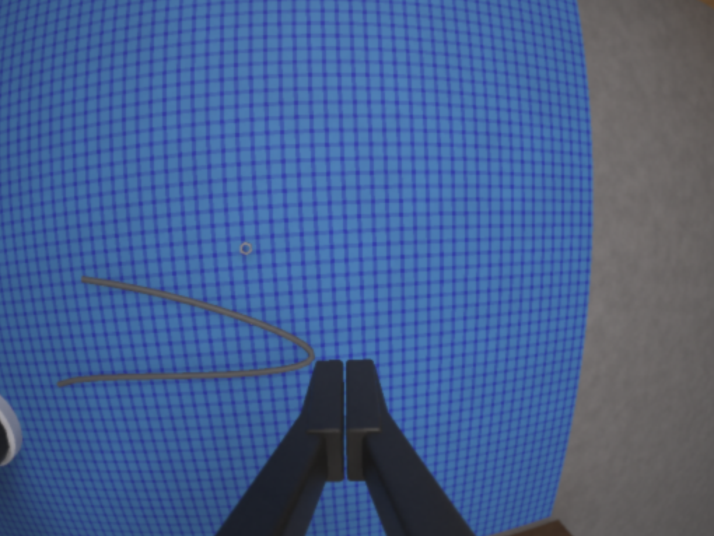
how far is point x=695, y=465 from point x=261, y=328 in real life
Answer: 266.9 cm
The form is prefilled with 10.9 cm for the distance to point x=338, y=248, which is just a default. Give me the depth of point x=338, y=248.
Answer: It's roughly 36.5 cm from the lens.
